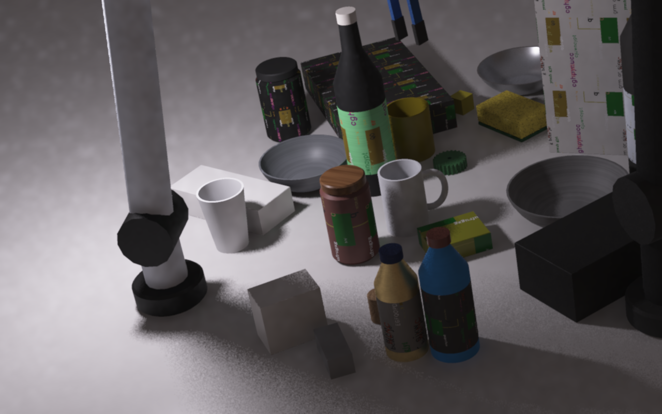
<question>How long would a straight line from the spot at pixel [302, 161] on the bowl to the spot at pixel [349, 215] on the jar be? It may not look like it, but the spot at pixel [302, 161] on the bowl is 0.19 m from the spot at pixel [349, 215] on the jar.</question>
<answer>0.19 m</answer>
